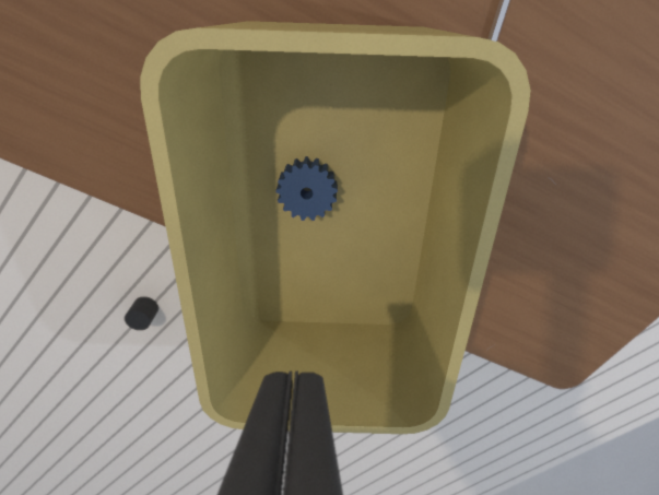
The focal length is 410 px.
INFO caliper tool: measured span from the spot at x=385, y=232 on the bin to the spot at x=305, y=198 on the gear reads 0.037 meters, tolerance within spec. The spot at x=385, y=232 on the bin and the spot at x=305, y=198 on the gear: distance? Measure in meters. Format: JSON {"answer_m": 0.037}
